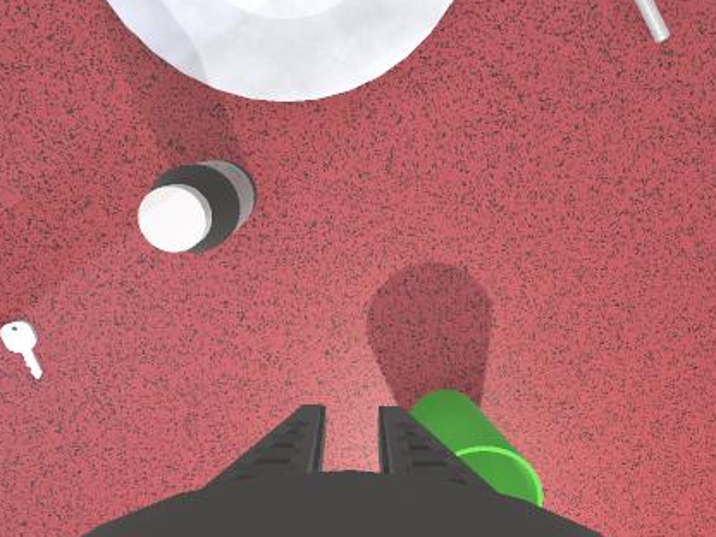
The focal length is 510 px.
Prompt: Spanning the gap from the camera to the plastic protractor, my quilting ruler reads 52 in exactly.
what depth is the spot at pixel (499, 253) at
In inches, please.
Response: About 14.3 in.

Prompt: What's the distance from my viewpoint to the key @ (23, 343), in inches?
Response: About 14 in.

